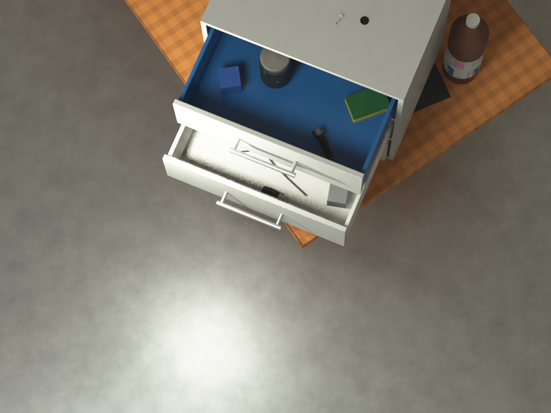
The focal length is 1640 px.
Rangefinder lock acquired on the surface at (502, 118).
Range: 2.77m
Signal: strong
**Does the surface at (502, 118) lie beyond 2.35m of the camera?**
Yes

